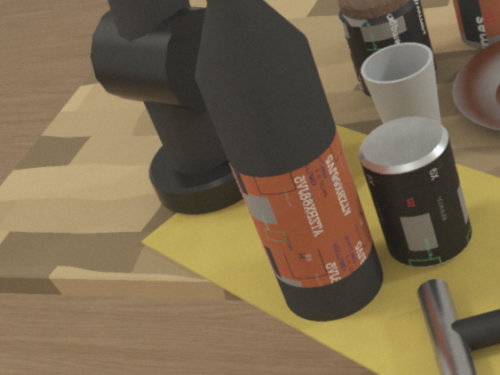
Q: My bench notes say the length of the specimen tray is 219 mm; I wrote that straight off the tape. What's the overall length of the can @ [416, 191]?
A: Around 126 mm
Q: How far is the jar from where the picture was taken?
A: Around 1016 mm
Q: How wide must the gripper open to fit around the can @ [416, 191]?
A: Around 72 mm
